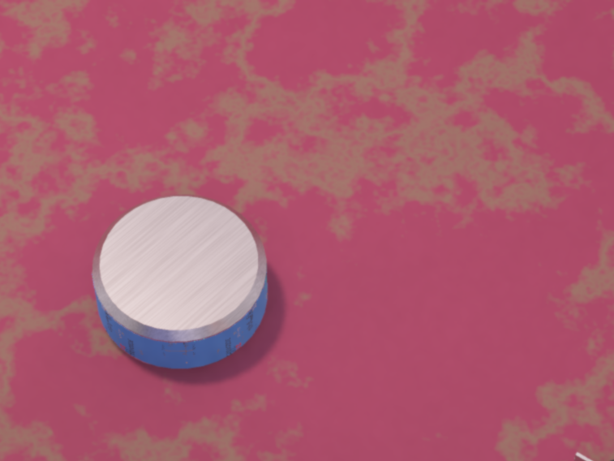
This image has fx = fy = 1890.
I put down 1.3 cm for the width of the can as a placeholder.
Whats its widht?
About 8.3 cm.
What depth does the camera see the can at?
About 90.9 cm.
